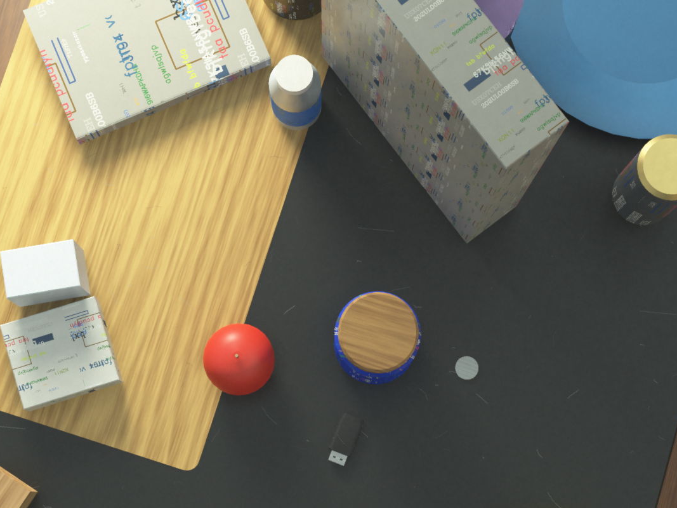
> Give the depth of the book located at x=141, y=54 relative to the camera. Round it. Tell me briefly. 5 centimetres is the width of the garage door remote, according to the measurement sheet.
153 centimetres, roughly.
